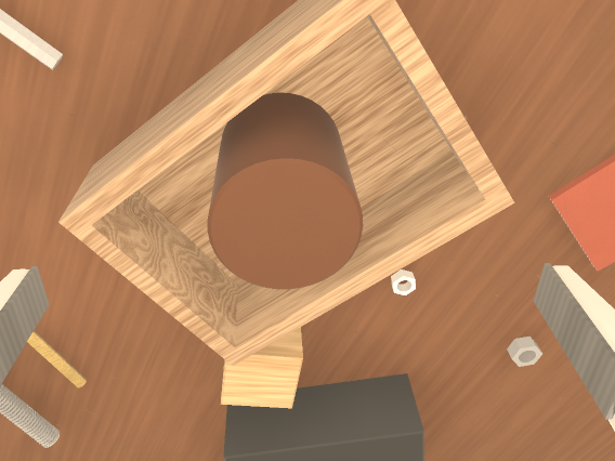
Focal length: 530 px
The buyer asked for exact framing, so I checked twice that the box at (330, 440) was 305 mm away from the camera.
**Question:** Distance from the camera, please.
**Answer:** 305 mm, going by the figure you gave.

